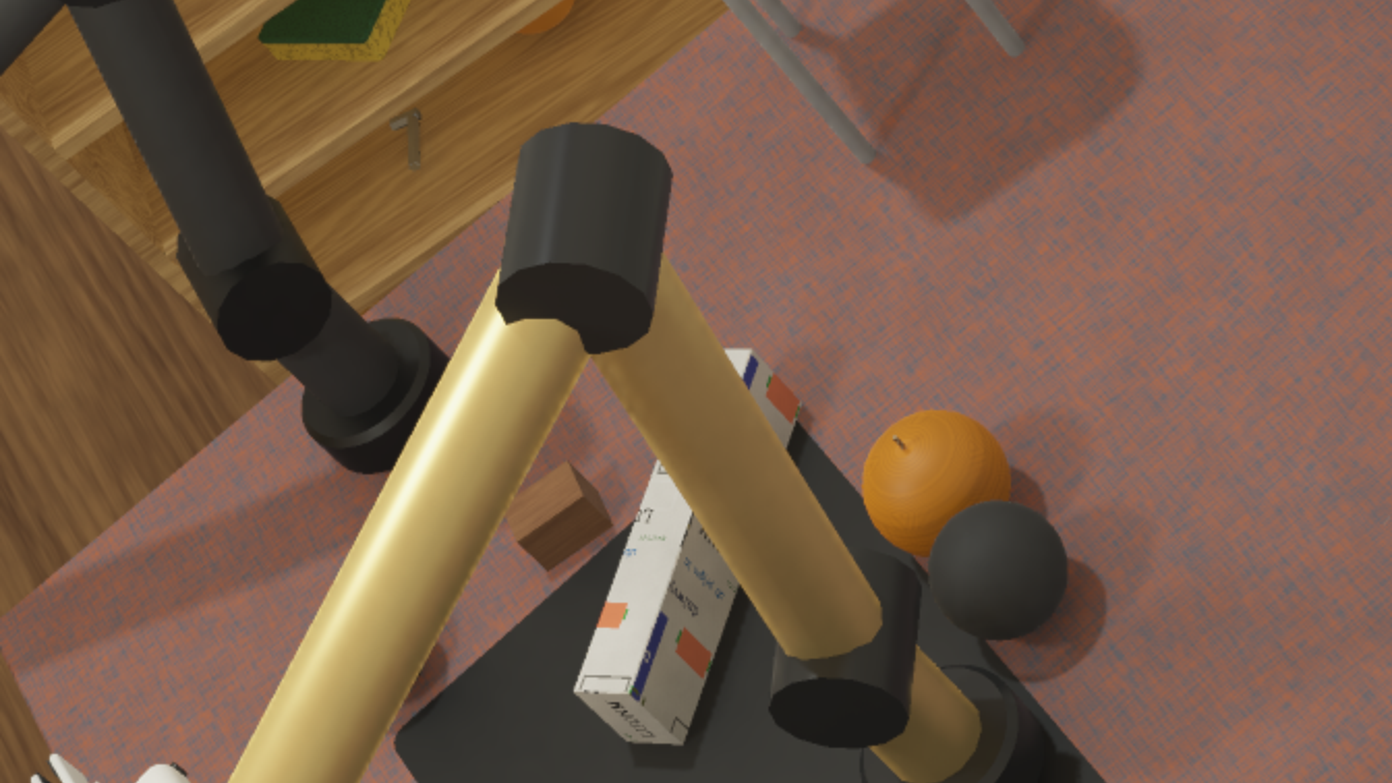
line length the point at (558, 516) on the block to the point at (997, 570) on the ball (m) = 0.3
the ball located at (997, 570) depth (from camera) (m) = 2.22
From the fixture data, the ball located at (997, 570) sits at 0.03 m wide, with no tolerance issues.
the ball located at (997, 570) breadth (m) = 0.03
